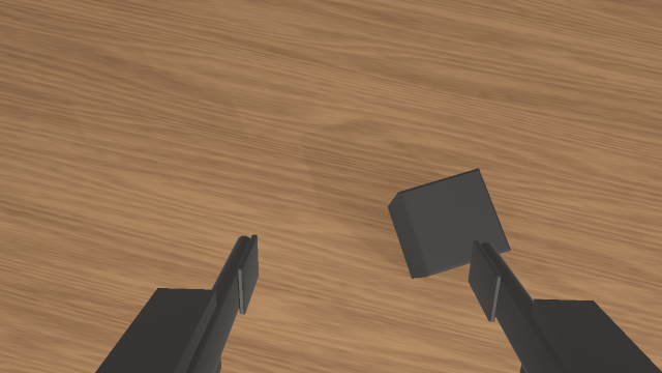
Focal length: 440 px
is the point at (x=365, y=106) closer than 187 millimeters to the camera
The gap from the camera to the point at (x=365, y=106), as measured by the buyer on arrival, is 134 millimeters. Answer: yes
